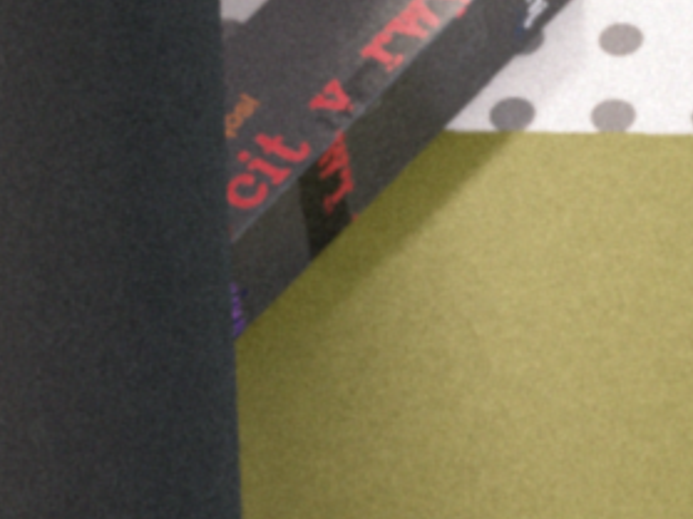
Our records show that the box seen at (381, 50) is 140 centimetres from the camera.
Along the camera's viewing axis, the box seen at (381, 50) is 140 centimetres out.
